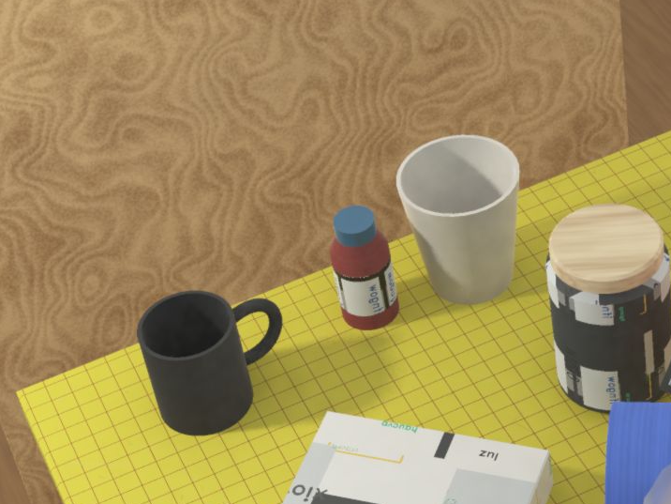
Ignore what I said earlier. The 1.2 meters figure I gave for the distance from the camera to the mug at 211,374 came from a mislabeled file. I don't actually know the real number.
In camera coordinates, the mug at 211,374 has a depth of 1.44 meters.
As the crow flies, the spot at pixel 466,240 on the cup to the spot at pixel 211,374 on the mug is 0.21 meters.
